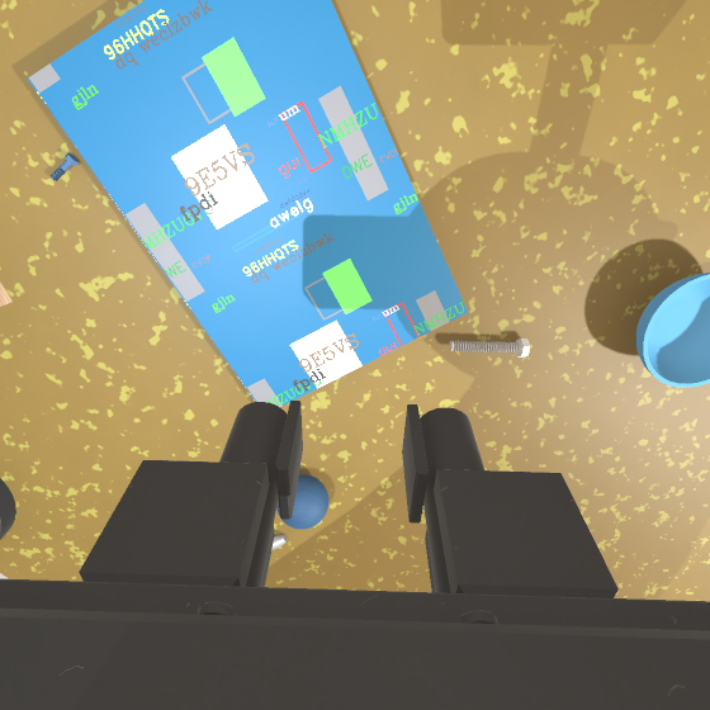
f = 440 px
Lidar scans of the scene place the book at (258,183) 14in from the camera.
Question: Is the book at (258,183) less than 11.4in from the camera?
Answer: no

